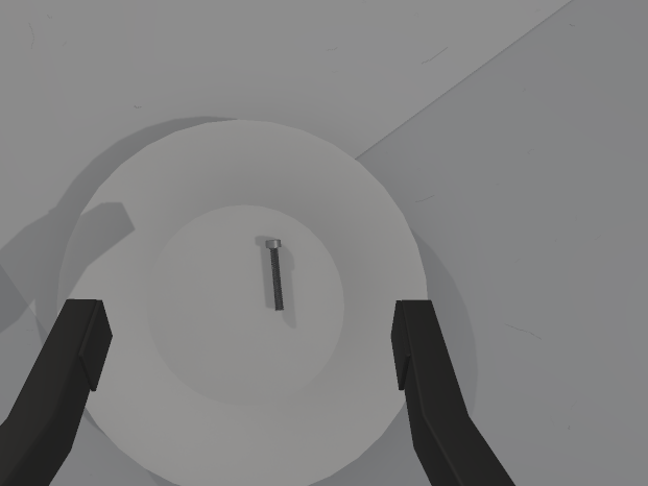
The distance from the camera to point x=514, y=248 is 244 mm.
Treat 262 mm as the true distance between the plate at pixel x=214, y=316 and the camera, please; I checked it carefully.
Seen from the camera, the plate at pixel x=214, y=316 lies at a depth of 262 mm.
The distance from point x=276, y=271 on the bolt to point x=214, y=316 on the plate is 35 mm.
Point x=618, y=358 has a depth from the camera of 253 mm.
